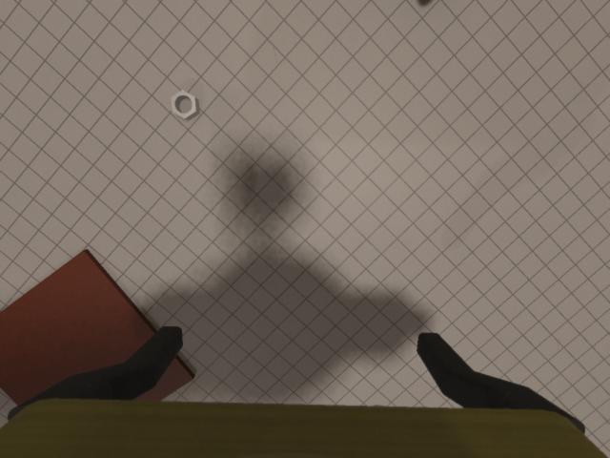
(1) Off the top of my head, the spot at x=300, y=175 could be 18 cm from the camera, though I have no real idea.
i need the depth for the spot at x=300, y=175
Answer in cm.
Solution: It's roughly 13.5 cm from the lens.
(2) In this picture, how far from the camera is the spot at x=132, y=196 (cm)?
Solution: I'd estimate 13.6 cm.
